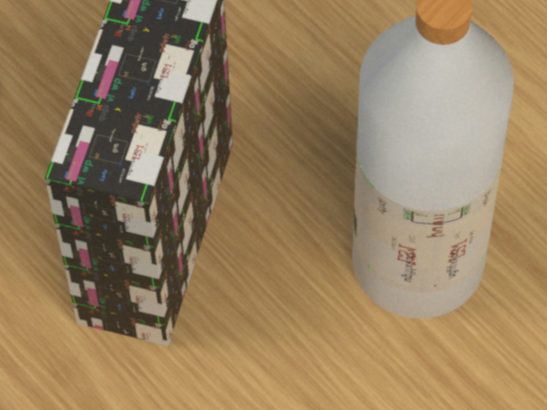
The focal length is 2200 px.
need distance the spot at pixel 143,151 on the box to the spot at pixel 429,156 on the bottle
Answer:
0.16m.
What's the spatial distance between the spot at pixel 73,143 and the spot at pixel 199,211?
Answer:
0.18m.
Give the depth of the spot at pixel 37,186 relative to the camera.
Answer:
1.49m.
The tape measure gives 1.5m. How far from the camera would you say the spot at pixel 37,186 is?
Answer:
1.5m.
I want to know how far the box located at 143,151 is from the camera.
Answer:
1.28m.
